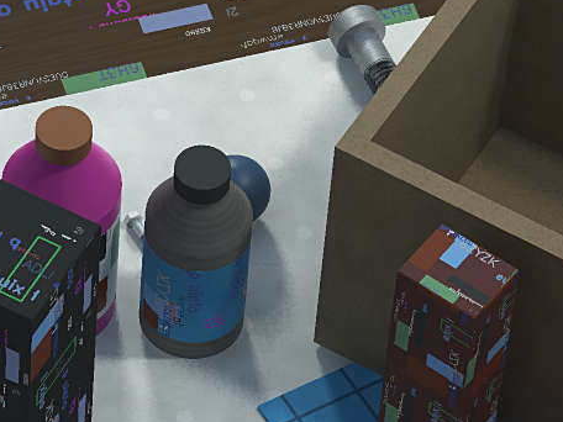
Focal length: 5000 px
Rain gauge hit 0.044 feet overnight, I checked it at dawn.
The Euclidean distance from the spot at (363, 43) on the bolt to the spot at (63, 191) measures 1 foot.
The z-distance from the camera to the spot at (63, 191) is 9 feet.
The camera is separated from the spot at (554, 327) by 9 feet.
